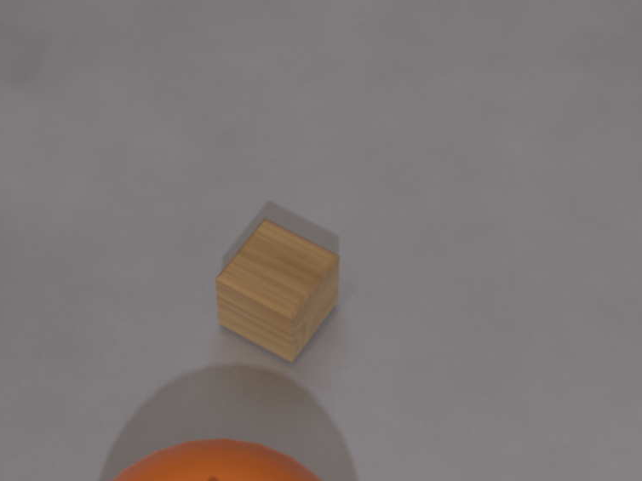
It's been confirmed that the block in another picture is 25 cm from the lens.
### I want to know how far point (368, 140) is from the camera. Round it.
46 cm

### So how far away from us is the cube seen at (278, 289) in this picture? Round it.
40 cm

